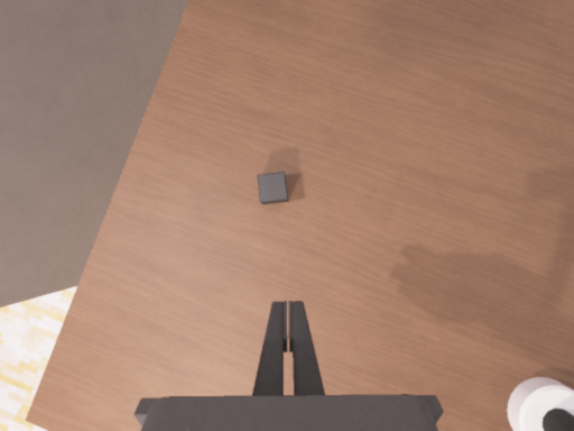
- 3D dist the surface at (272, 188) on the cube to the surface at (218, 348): 23.5 centimeters.
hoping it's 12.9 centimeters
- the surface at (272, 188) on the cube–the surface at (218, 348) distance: 23.5 centimeters.
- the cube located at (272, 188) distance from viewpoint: 31.3 centimeters.
